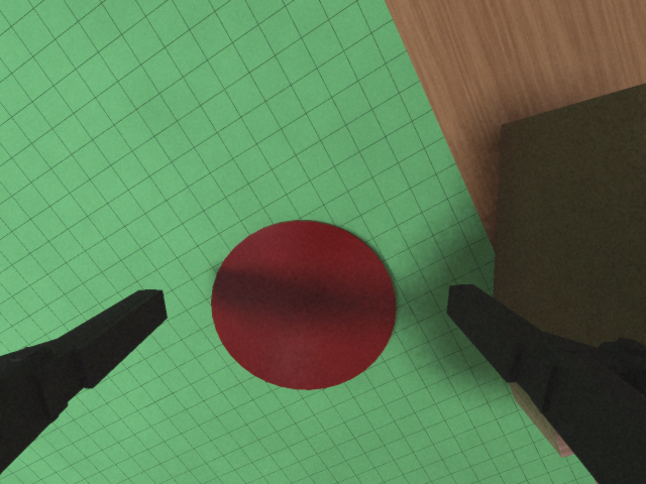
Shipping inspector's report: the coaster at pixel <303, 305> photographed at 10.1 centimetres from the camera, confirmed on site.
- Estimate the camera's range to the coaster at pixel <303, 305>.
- 10.1 centimetres
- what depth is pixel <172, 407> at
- approx. 11.7 centimetres
